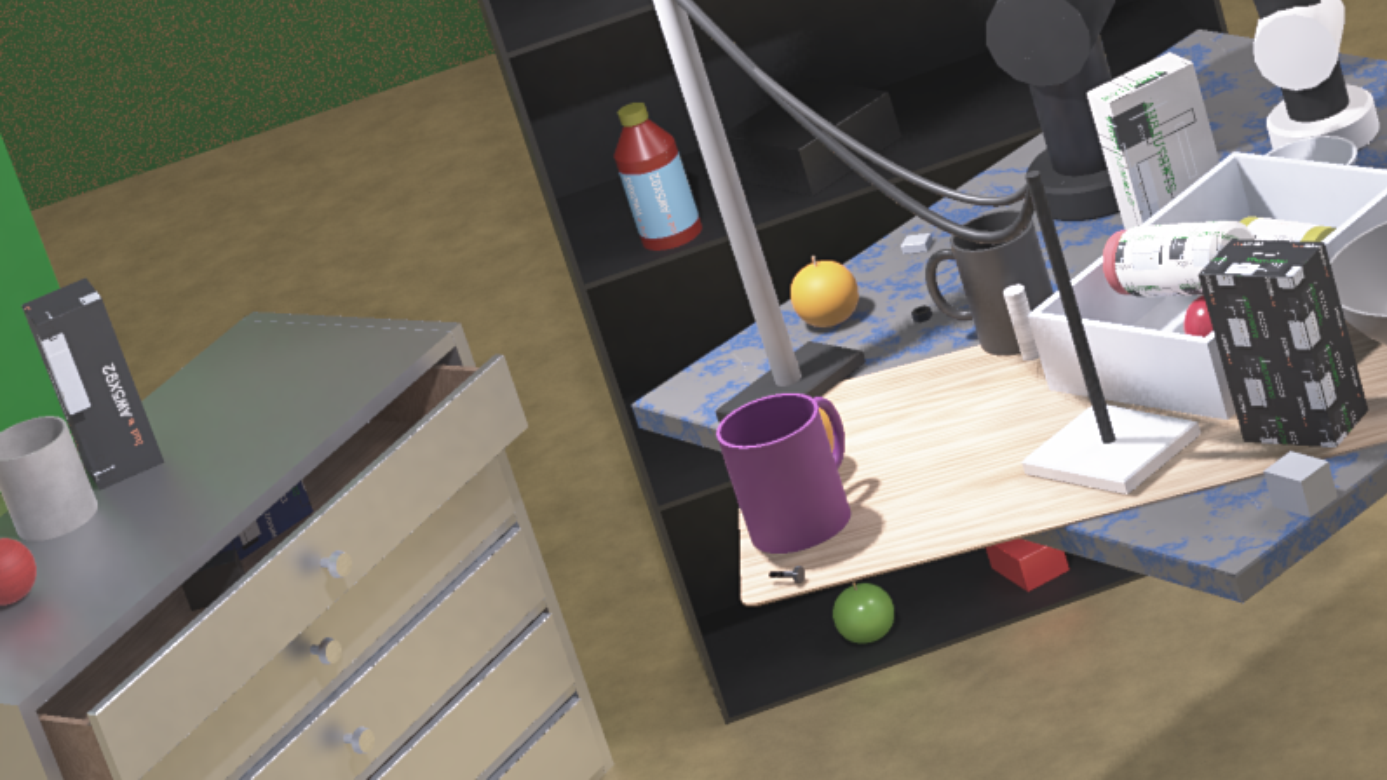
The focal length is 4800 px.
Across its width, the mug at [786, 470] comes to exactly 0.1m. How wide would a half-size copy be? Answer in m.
That comes to 0.05 m.
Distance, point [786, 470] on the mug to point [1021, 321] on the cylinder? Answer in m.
It comes to 0.32 m.
